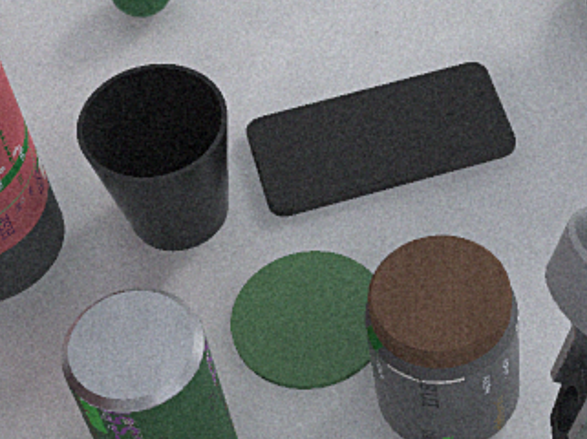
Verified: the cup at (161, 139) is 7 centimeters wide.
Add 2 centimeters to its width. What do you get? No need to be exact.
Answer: 9 centimeters
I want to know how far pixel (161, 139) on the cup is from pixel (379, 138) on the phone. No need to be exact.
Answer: approx. 12 centimeters
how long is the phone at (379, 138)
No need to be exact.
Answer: approx. 14 centimeters
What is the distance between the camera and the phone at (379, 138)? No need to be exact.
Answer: approx. 92 centimeters
